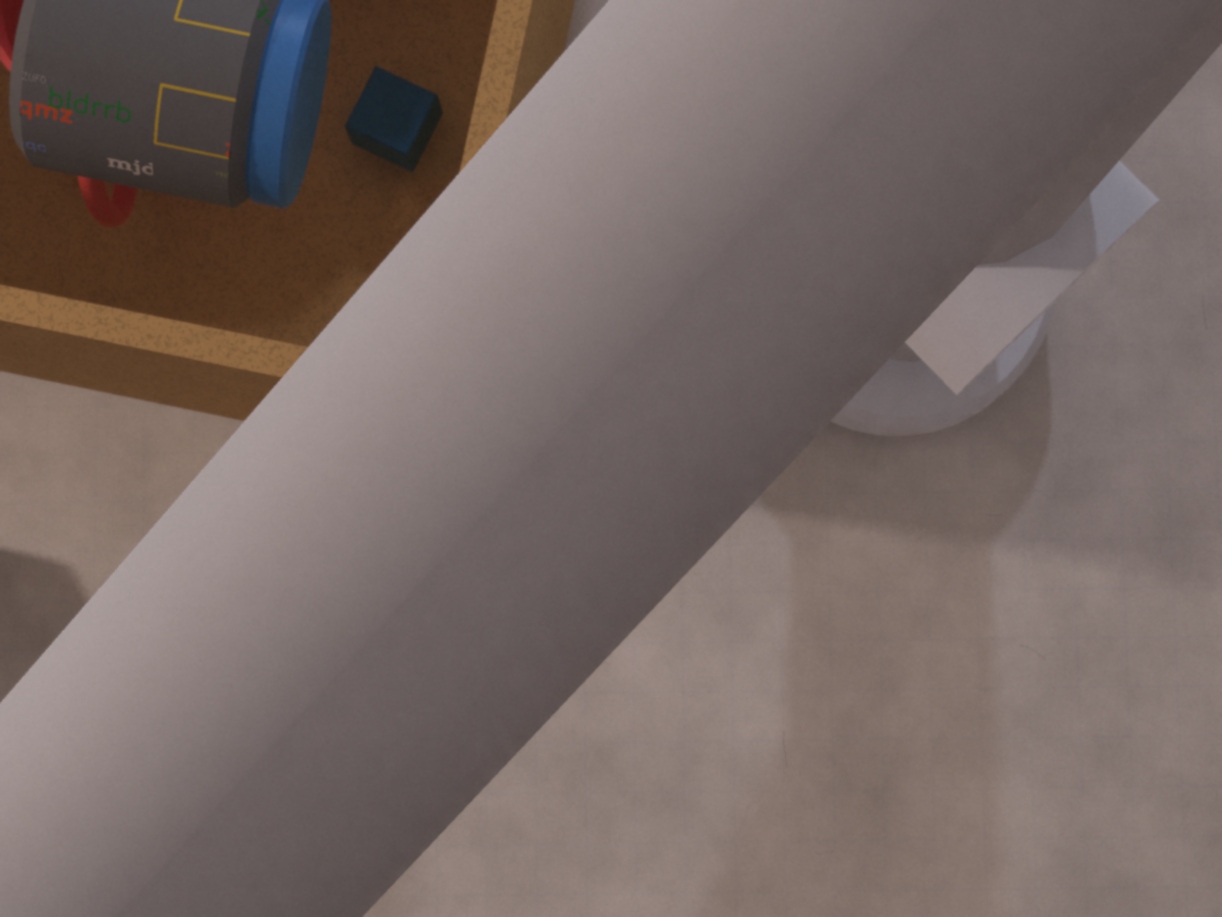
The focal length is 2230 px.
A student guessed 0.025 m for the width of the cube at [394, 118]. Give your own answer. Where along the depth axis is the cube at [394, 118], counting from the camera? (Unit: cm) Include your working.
Actual size ≈ 3.5 cm
Endpoints: (357, 100), (430, 137)
Apparent size = √((430 - 357)² + (137 - 100)²) = 82 px
Depth = focal length × actual size / apparent size = 2230 × 3.5 / 82 = 95.2 cm
